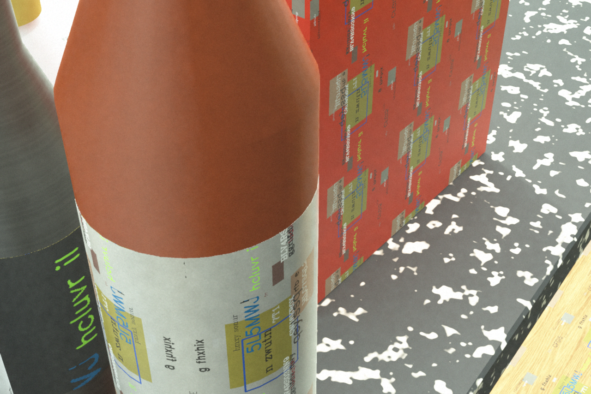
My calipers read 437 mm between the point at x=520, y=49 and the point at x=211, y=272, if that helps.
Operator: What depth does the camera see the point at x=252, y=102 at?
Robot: 230 mm.
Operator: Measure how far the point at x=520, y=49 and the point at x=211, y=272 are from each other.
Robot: 437 mm.
